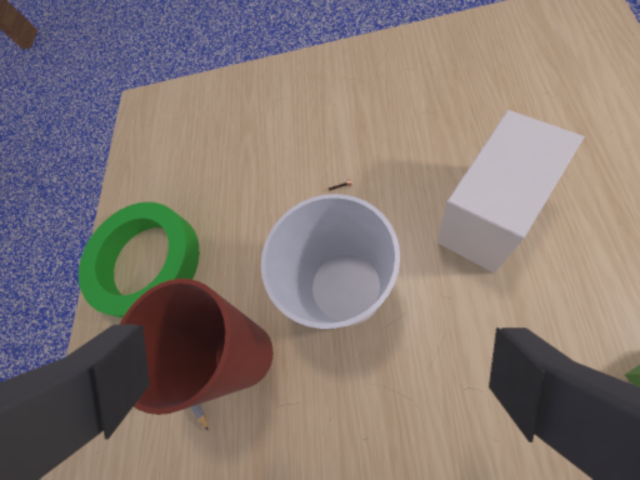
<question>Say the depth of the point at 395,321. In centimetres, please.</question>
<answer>27.8 cm.</answer>
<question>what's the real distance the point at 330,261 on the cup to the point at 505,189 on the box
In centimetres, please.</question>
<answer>14.5 cm.</answer>
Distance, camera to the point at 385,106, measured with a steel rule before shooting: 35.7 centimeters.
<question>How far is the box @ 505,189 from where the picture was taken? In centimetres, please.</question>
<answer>22.1 cm.</answer>
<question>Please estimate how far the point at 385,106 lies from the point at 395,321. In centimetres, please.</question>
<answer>21.5 cm.</answer>
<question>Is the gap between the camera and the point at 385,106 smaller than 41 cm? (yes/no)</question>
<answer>Yes.</answer>
